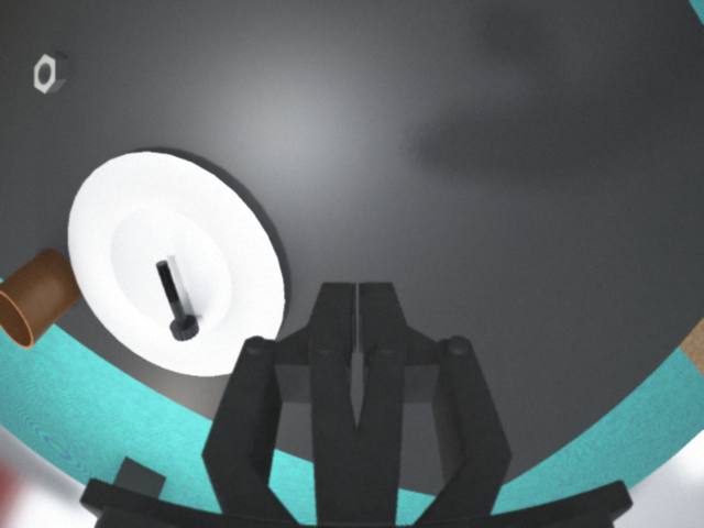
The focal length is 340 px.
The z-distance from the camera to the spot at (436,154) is 9 inches.
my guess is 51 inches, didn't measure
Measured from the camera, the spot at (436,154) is 9 inches away.
